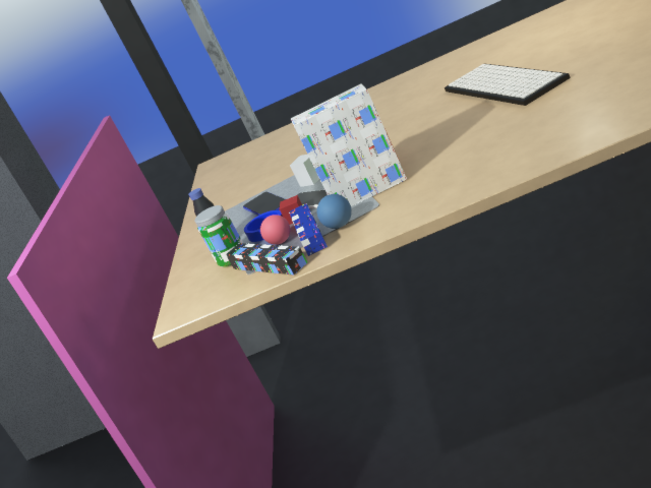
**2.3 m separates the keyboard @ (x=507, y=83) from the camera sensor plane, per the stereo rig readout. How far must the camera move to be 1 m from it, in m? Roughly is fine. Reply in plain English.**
It works out to 1.3 m.

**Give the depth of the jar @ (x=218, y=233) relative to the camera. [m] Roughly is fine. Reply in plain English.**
2.1 m from the camera.

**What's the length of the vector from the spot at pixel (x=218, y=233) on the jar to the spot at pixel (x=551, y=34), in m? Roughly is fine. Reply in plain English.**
I get 1.1 m.

